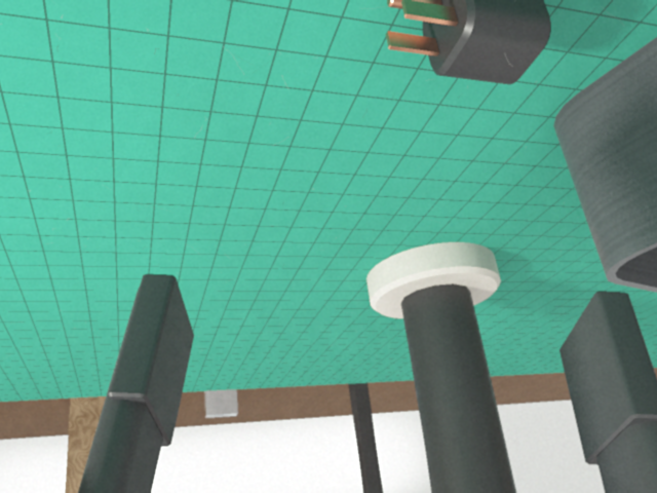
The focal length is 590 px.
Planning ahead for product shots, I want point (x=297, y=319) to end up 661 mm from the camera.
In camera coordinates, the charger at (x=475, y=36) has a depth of 177 mm.
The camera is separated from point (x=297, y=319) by 477 mm.
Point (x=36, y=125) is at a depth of 233 mm.
